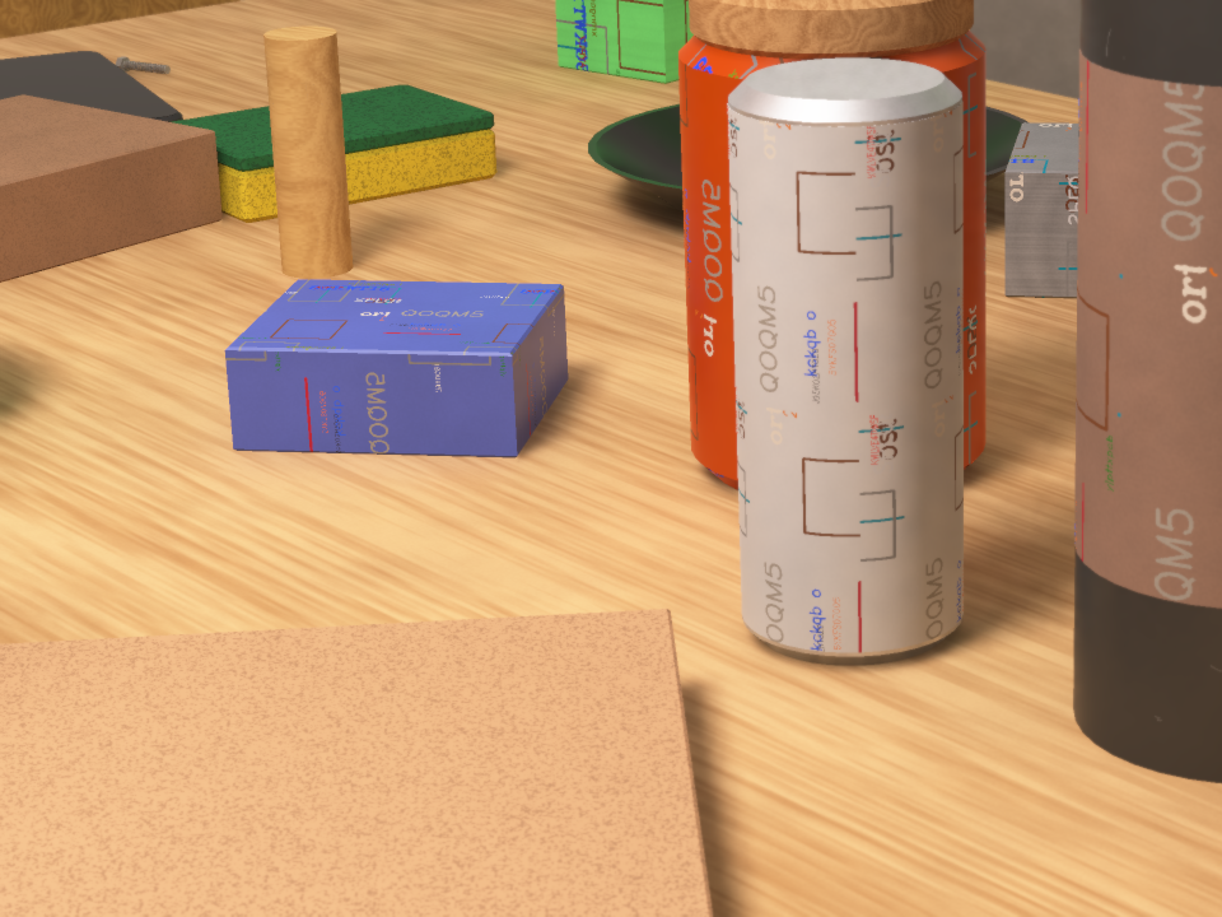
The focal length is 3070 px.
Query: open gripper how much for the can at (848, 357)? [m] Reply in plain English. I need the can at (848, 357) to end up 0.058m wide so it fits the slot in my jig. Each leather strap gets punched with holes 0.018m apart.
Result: That'd be about 0.052m.
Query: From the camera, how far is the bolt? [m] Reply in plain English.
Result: Its depth is about 1.355m.
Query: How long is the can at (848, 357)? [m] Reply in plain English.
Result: Roughly 0.139m at its longest.
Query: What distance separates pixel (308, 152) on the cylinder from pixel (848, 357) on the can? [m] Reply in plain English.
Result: That's roughly 0.389m.
